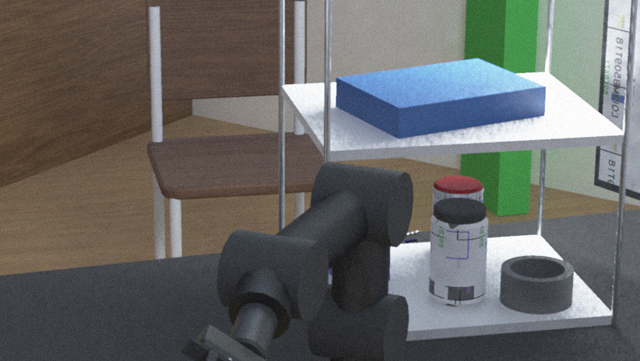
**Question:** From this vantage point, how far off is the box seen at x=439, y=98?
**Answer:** It's about 2.29 m away.

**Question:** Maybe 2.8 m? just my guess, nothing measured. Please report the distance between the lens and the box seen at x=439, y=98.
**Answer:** About 2.29 m.

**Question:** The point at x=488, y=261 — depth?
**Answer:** I'd say 2.55 m.

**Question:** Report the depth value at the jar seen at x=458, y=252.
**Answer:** That's 2.36 m.

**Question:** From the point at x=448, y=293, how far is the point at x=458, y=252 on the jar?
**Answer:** It comes to 0.06 m.

